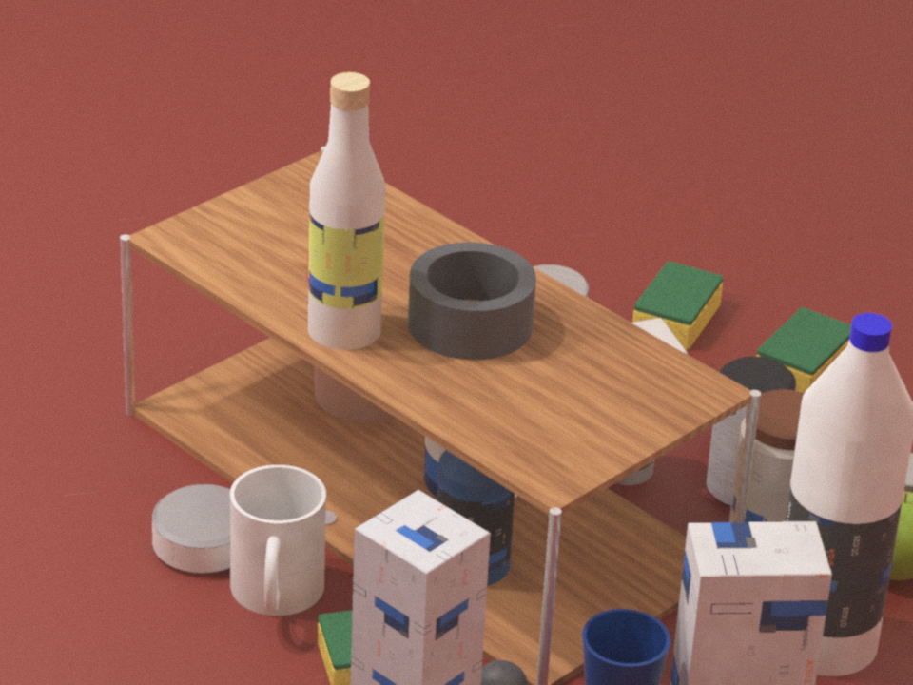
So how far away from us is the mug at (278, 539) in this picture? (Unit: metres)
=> ~2.19 meters
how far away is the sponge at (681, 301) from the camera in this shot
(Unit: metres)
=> ~2.59 meters
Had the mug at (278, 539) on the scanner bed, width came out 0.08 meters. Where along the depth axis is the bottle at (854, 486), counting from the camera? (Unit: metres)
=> ~2.21 meters
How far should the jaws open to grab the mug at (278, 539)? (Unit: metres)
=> 0.08 meters
